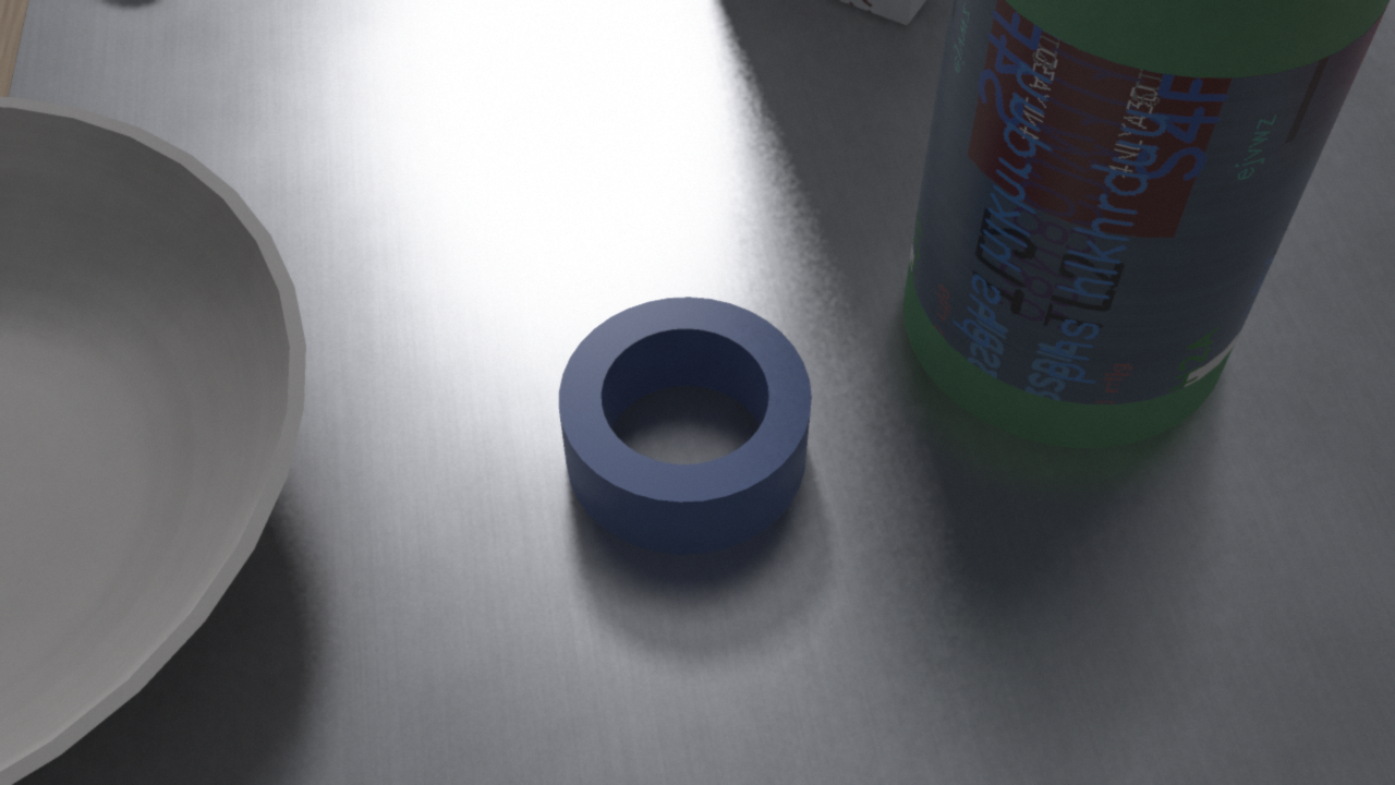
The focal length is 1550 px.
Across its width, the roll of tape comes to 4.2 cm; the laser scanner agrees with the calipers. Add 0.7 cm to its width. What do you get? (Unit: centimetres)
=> 4.9 cm
